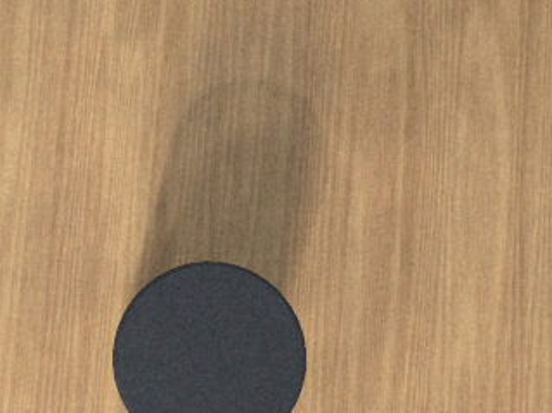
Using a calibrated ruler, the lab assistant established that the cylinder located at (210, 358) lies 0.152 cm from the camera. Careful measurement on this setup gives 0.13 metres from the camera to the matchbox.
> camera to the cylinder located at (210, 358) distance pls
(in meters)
Roughly 0.152 metres. The 0.152 cm figure must have the wrong number or unit.
